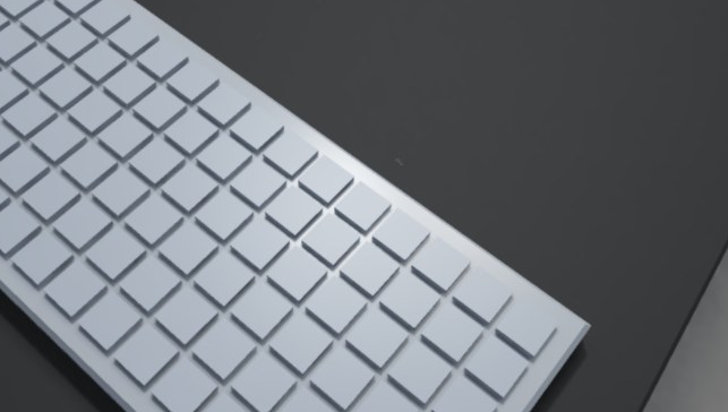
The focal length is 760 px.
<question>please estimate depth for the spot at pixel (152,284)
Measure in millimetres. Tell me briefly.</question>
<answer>273 mm or so.</answer>
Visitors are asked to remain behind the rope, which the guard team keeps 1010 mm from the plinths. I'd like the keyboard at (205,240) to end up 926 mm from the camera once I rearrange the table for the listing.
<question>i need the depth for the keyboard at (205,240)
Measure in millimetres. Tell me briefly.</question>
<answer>The camera is 283 mm from the keyboard at (205,240).</answer>
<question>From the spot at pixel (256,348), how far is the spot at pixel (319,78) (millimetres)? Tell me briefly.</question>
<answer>136 mm or so.</answer>
